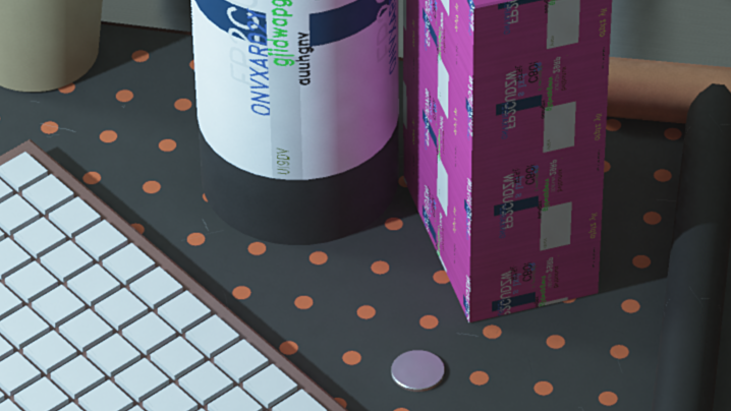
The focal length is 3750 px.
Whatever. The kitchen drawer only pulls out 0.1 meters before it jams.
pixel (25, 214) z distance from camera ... 1.63 meters.
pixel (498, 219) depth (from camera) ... 1.56 meters.
